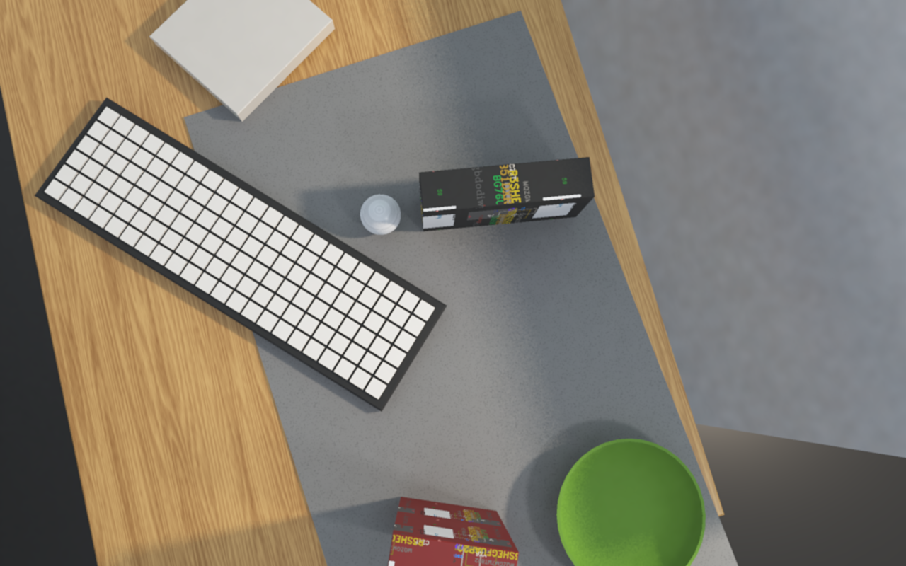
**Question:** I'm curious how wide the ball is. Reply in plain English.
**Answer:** The ball has a width of 0.041 metres.

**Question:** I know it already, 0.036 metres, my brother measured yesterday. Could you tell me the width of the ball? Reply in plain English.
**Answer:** The ball has a width of 0.036 metres.

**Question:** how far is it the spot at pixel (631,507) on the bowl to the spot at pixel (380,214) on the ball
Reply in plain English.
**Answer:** The 3D distance between the spot at pixel (631,507) on the bowl and the spot at pixel (380,214) on the ball comes to 0.351 metres.

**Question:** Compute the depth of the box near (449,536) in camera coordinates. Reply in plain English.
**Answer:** The box near (449,536) sits 0.495 metres from the camera.

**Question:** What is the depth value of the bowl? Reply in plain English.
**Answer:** The camera is separated from the bowl by 0.633 metres.

